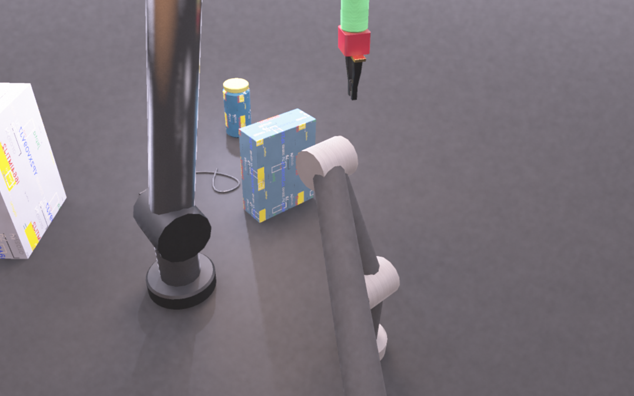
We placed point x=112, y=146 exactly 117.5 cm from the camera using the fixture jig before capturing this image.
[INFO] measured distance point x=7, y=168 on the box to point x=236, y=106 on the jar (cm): 50.5
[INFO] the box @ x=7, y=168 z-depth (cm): 80.2
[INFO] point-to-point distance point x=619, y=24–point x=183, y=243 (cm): 205
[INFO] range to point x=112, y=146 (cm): 117.5
